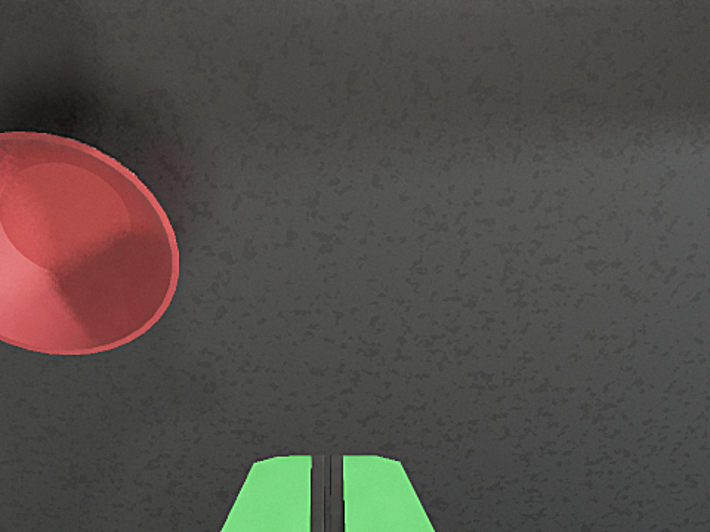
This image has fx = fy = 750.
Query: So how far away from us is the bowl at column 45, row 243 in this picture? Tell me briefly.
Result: Around 35.6 centimetres.
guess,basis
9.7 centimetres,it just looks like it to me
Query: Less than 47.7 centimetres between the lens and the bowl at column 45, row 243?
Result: yes
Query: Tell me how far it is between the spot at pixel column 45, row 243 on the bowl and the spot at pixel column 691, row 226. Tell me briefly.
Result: Roughly 31.4 centimetres.
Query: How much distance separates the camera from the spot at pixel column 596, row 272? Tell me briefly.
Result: Somewhere near 38.6 centimetres.
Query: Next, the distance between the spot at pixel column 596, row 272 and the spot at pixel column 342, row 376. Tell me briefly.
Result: Looks like 14.5 centimetres.
